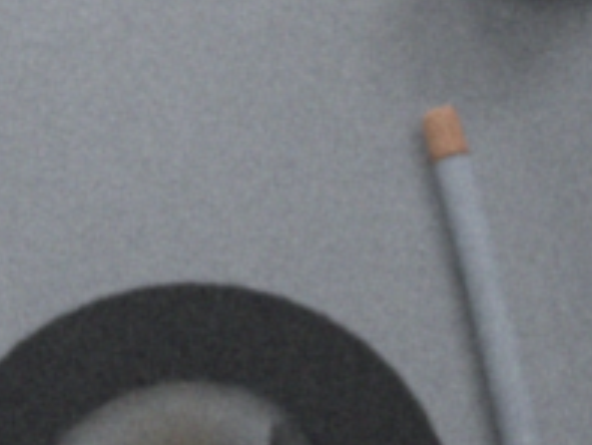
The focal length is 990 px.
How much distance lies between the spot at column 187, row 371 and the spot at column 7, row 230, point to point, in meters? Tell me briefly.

Close to 0.062 m.

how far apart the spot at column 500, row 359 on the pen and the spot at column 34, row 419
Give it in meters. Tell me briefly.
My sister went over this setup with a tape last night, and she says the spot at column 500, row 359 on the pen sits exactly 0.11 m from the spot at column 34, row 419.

That's given as 0.11 m.

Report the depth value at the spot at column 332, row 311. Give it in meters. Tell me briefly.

Depth: 0.245 m.

